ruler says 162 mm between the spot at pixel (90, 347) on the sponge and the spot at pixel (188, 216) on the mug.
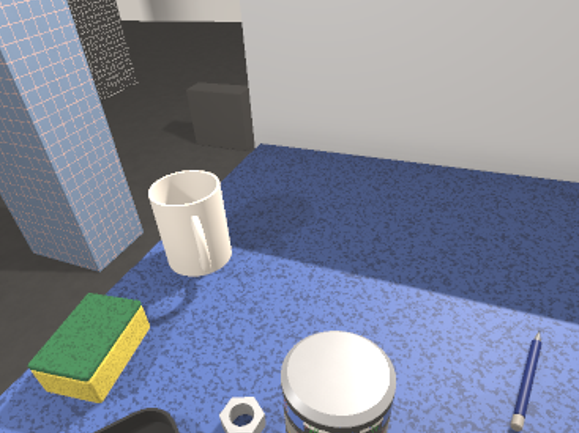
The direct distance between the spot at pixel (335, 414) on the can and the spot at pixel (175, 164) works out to 2048 mm.
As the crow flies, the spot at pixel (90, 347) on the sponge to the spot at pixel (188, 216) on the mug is 162 mm.
